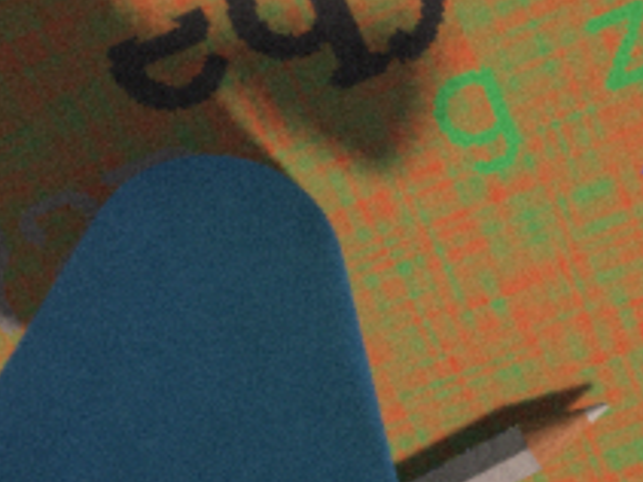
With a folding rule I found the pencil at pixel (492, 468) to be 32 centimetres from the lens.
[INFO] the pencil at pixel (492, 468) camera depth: 32 centimetres
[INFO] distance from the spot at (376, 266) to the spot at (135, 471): 14.9 centimetres
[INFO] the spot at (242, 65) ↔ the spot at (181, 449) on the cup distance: 13.3 centimetres
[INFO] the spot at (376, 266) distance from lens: 31.1 centimetres
